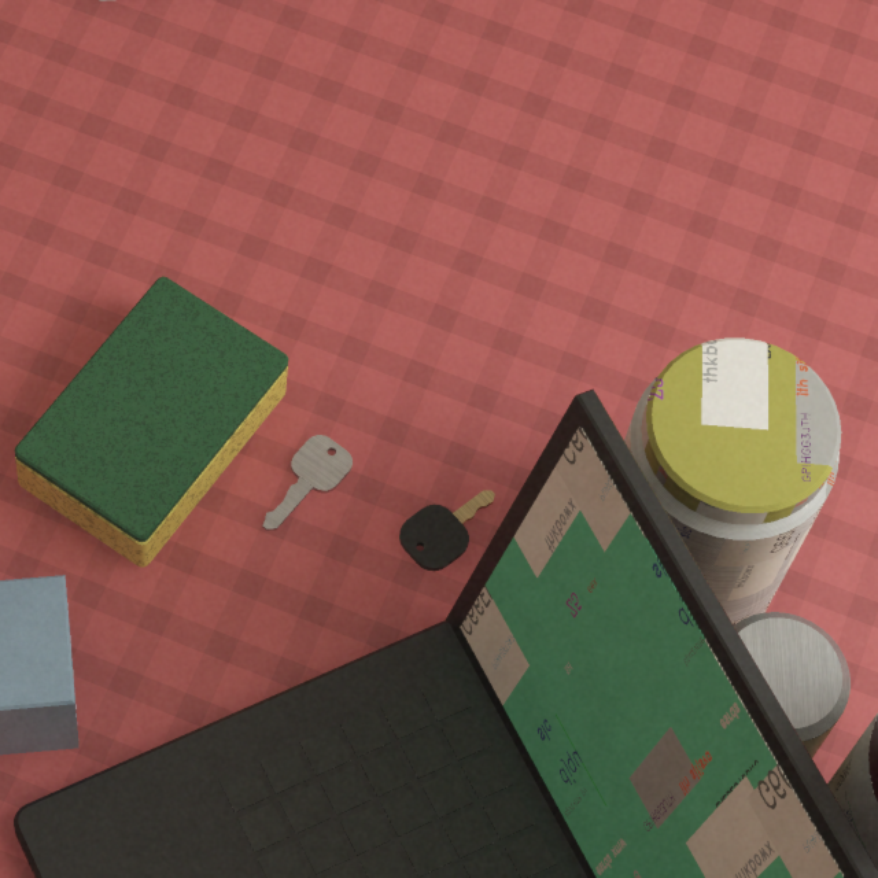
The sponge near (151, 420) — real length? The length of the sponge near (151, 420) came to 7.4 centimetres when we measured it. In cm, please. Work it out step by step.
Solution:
Physical span = 7.4 cm (from the question)
Answer: 7.4 cm
